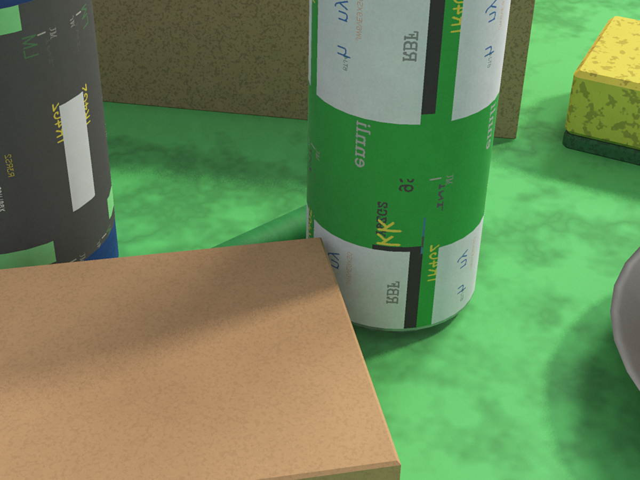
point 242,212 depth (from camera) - 381 mm
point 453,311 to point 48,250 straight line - 120 mm
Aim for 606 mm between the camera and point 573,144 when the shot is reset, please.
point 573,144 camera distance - 418 mm
